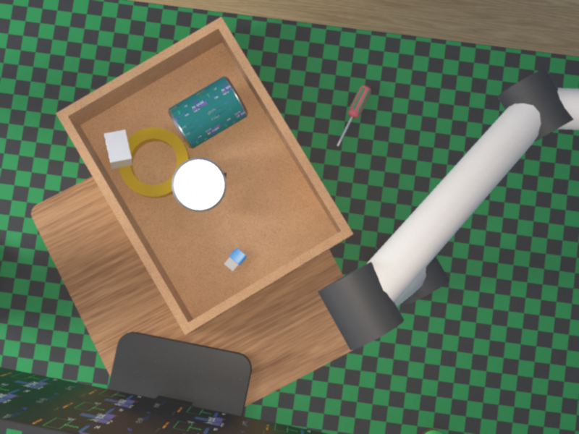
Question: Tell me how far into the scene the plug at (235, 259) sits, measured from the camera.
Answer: ~50.8 inches

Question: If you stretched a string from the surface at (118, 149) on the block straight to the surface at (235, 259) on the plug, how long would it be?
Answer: ~10 inches

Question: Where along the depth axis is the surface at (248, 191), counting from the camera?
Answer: ~51.7 inches

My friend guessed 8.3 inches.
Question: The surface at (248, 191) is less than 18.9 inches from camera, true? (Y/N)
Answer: N

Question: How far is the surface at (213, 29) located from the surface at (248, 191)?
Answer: ~10.4 inches

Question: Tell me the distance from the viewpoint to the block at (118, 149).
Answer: ~49.1 inches

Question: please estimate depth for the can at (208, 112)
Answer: ~49.2 inches

